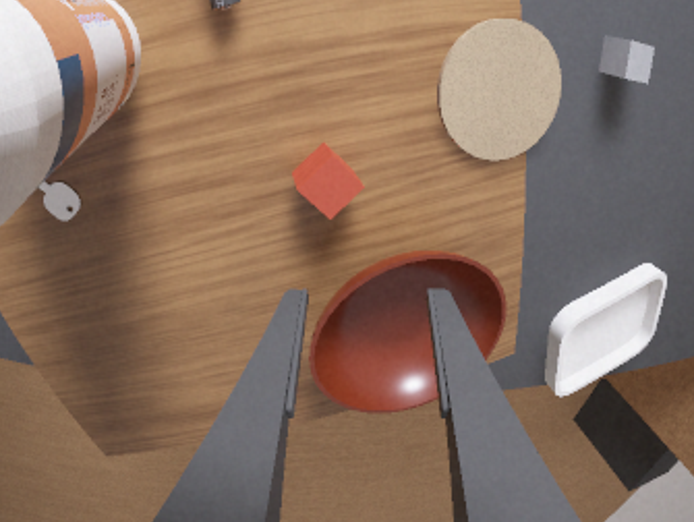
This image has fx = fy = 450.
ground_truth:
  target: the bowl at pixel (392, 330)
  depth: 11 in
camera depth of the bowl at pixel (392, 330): 11 in
